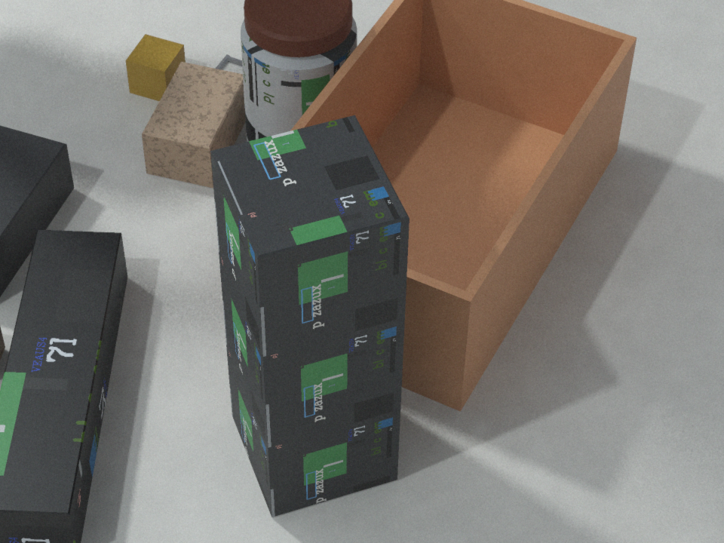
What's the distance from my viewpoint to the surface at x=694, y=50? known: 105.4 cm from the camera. 105.4 cm
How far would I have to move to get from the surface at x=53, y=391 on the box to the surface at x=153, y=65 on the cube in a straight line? approximately 25.7 cm
